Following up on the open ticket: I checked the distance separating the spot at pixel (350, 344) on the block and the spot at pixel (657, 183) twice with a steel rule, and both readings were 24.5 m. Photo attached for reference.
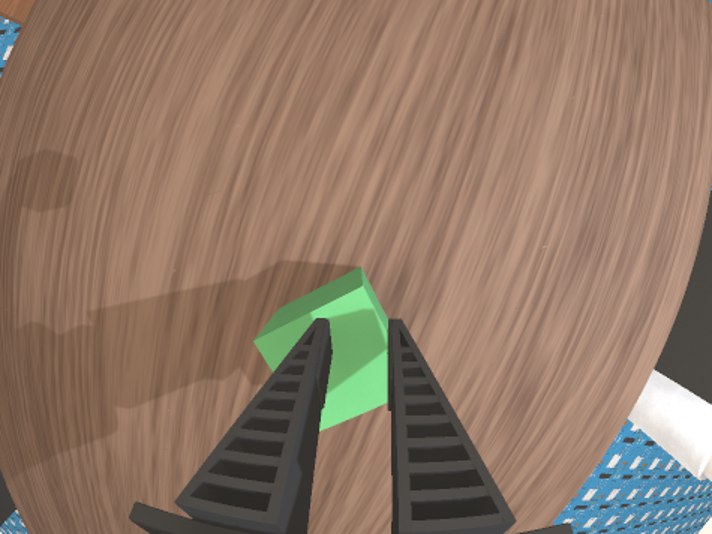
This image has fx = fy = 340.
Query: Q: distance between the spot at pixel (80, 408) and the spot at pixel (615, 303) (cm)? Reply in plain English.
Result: Approximately 42.4 centimetres.
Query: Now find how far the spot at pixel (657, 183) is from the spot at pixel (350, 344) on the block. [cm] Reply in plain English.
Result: I think there's been a mix-up: it looks like 24.5 centimetres, not 24.5 m.
